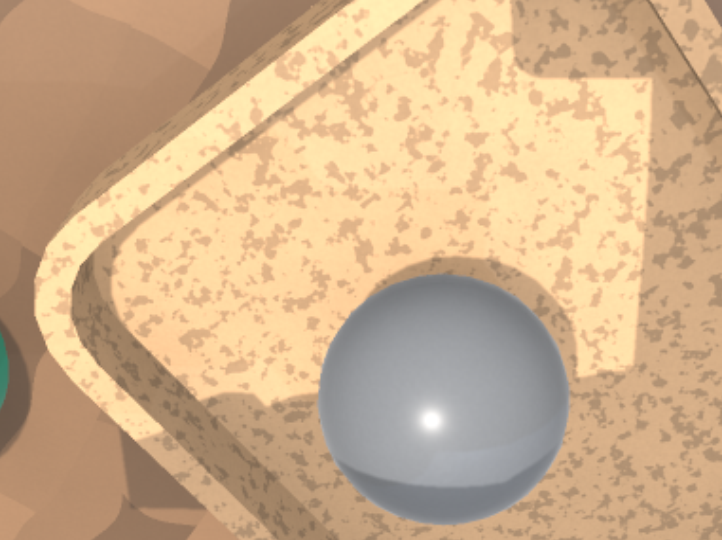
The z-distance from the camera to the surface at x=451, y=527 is 8.3 inches.
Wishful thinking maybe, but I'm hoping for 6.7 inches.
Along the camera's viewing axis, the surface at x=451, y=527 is 8.3 inches out.
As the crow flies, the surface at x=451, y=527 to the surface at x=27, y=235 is 3.8 inches.
